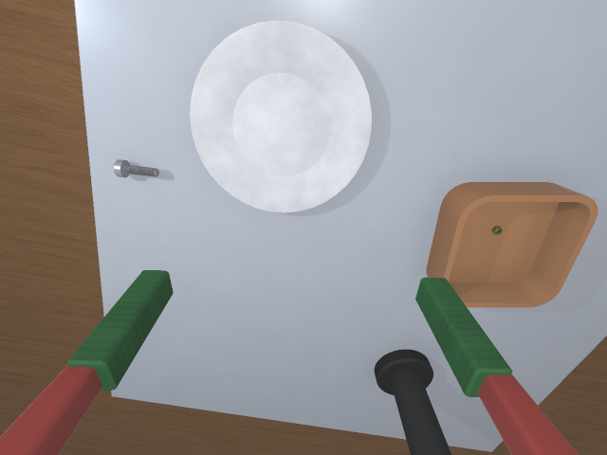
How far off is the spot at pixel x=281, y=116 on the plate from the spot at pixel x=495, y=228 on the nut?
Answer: About 28.6 cm.
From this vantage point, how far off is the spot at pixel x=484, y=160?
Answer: About 31.8 cm.
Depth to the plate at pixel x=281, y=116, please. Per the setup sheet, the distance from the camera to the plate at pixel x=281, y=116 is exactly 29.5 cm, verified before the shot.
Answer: 29.5 cm.
